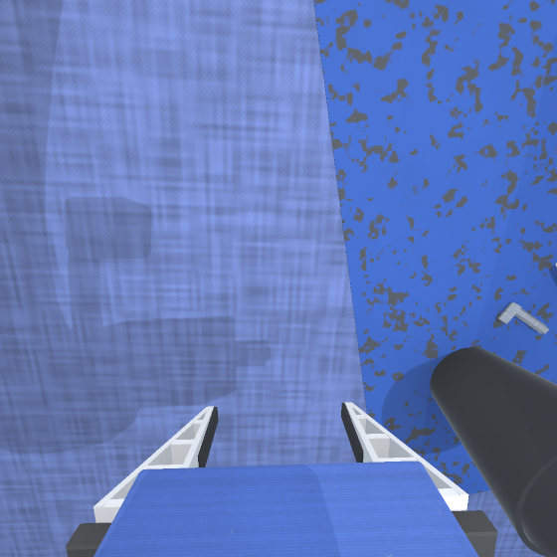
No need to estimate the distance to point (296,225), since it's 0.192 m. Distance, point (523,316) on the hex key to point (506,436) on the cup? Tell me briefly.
Straight line: 0.102 m.
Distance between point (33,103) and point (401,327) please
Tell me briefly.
Straight line: 0.279 m.
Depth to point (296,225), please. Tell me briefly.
According to the information above, 0.192 m.
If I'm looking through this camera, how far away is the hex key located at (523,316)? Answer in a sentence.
It's 0.211 m away.
